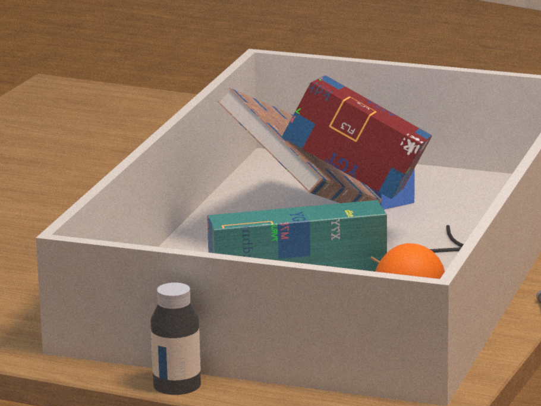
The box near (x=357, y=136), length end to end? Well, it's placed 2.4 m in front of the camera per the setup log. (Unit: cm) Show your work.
Distance from the camera ~ 240.0 cm (as stated)
Endpoints: (299, 103), (414, 168)
Size in pixels = sqrt((414 - 299)**2 + (168 - 103)**2) = 132 px
Focal length ~ 2400 px
True size = distance from the camera * size in pixels / focal length = 240.0 * 132 / 2400 = 13.2 cm
